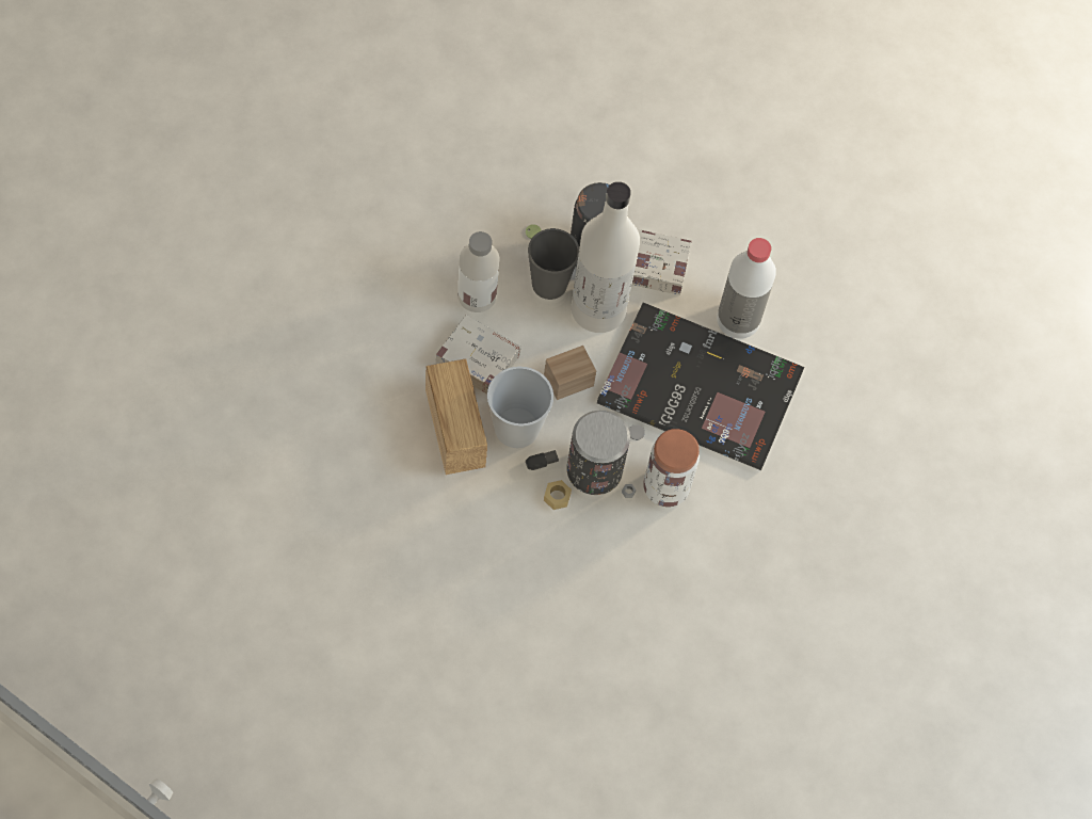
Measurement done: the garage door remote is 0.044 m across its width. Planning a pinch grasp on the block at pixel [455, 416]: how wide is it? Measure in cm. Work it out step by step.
Distance from the camera ≈ 273.5 cm
Edges: (433, 422), (478, 411)
Span in the image = √((478 - 433)² + (422 - 411)²) = 46 px
Focal length ≈ 2120 px
Physical span = distance from the camera × span in the image / focal length = 273.5 × 46 / 2120 = 5.9 cm
